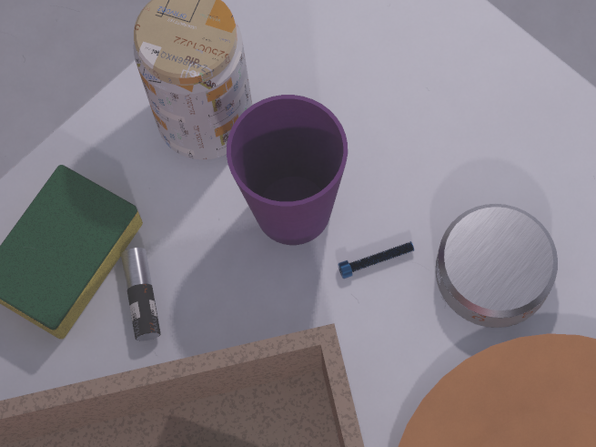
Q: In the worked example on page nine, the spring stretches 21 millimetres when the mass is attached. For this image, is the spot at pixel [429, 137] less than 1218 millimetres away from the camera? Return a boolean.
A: true
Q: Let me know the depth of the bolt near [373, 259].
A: approximately 890 millimetres
